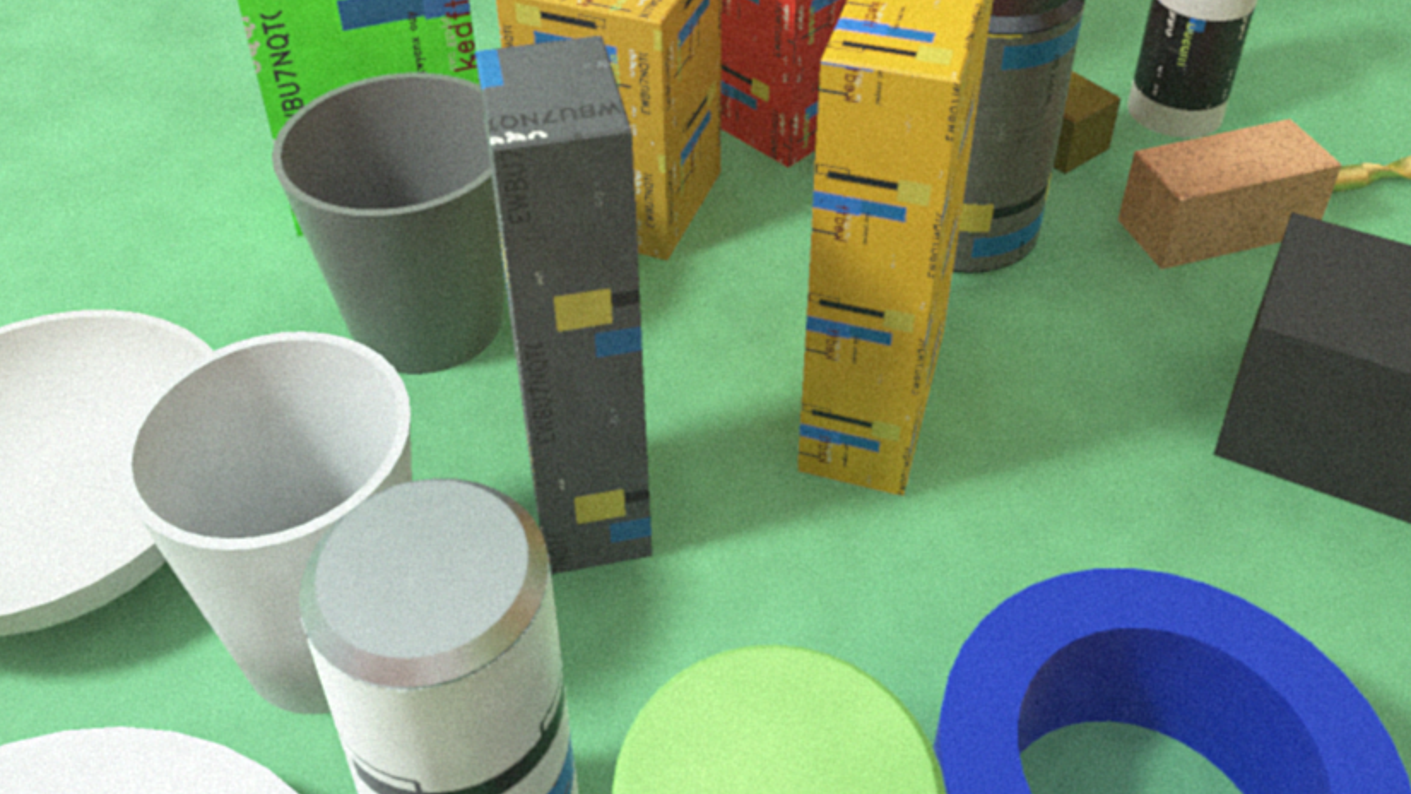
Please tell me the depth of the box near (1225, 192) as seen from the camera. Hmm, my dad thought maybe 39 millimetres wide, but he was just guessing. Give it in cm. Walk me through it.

Real size ≈ 4.9 cm
Edge pixels: (1218, 133), (1242, 251)
Size in the image = √((1242 − 1218)² + (251 − 133)²) = 120 px
Focal length ≈ 1350 px
Depth = focal length × real size ÷ size in the image = 1350 × 4.9 ÷ 120 = 55.1 cm
